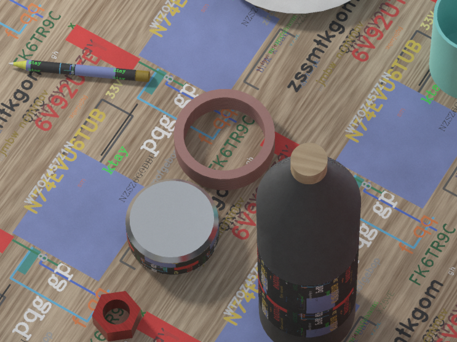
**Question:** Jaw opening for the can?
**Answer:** 0.08 metres

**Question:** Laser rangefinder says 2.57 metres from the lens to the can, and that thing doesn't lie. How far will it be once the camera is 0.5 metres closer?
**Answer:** 2.07 metres

